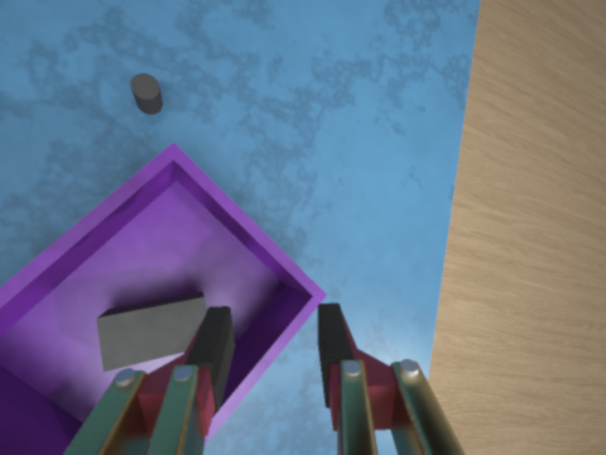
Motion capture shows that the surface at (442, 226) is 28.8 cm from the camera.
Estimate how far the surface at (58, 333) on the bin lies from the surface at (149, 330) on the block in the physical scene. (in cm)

It comes to 5.7 cm.

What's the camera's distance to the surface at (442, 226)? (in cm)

The camera is 28.8 cm from the surface at (442, 226).

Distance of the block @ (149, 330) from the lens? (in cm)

The camera is 17.3 cm from the block @ (149, 330).

